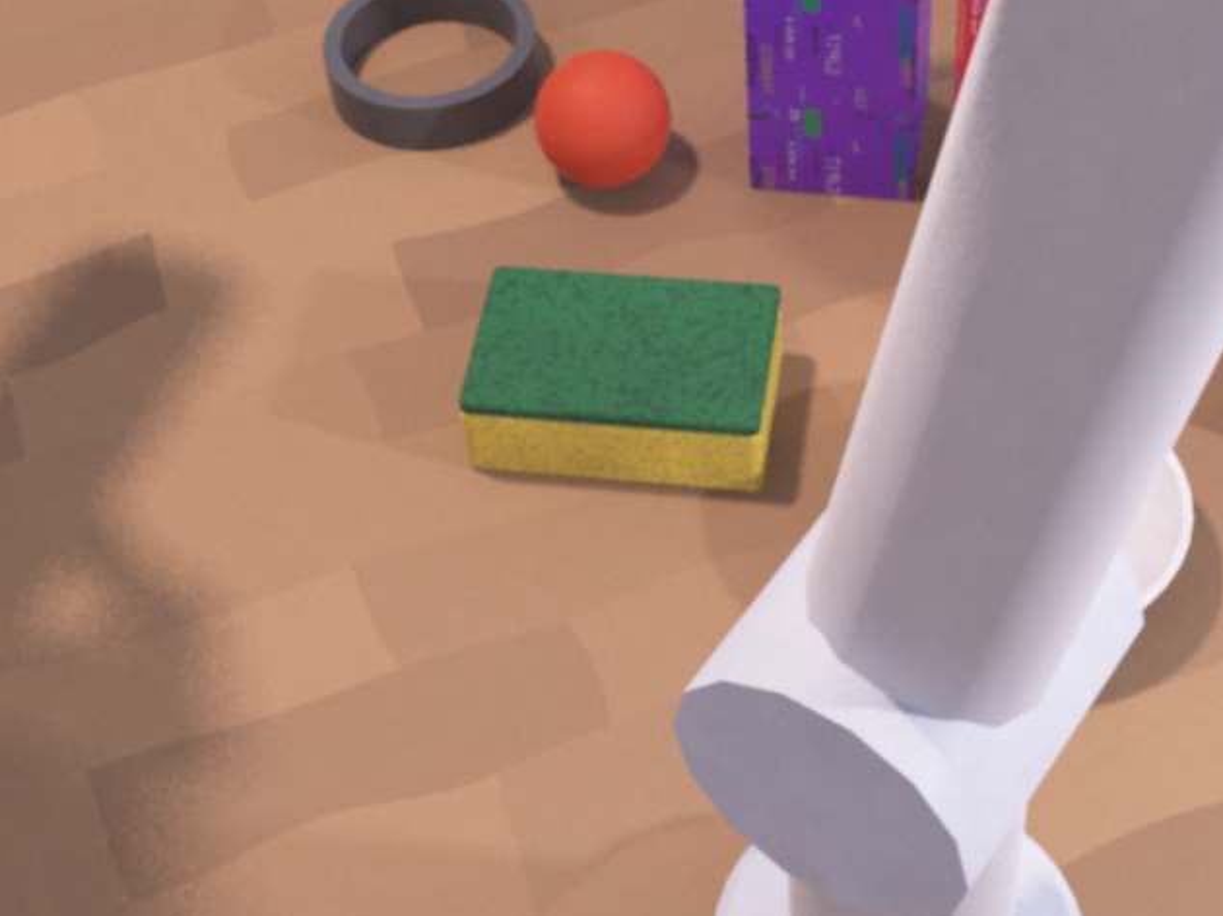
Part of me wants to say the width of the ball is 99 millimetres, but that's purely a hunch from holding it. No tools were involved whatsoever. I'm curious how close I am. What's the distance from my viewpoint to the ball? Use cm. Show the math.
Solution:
Real size ≈ 5.3 cm
Edge pixels: (542, 88), (662, 148)
Size in the image = √((662 - 542)² + (148 - 88)²) = 134 px
Focal length ≈ 2390 px
Distance from the camera = focal length × real size / size in the image = 2390 × 5.3 / 134 = 94.5 cm
